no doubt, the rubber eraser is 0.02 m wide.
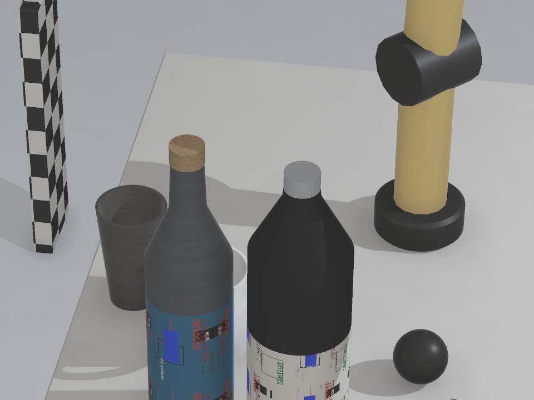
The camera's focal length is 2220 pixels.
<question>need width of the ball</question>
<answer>0.05 m</answer>
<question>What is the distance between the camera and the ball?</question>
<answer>2 m</answer>
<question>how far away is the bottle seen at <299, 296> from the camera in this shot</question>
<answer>1.79 m</answer>
